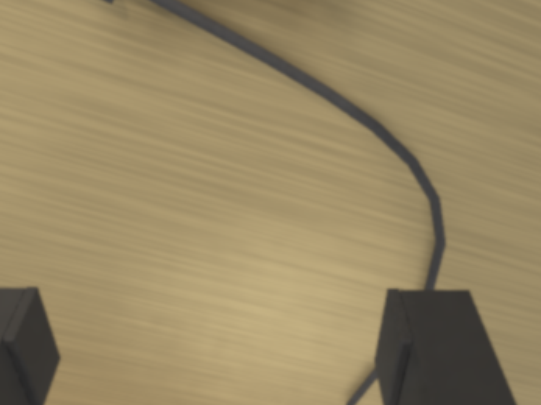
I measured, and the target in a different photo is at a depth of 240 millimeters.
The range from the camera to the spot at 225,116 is 202 millimeters.
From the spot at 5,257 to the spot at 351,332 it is 160 millimeters.
